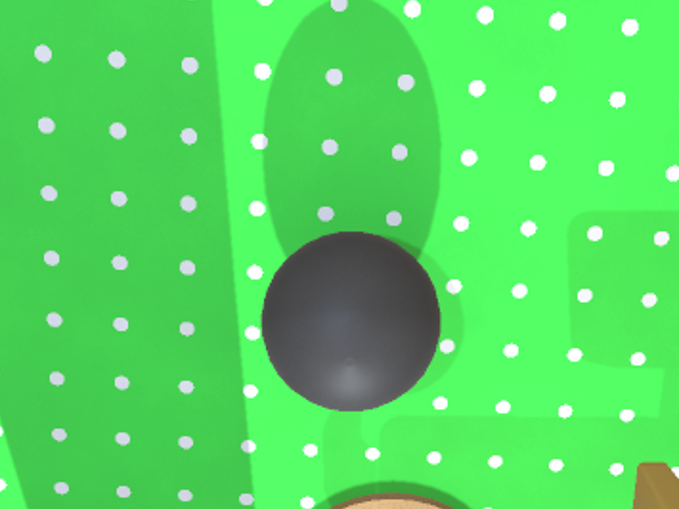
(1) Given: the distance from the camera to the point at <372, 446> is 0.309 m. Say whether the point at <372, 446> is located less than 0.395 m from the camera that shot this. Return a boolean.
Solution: true
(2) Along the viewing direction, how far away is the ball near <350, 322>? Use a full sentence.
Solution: The camera is separated from the ball near <350, 322> by 0.237 m.
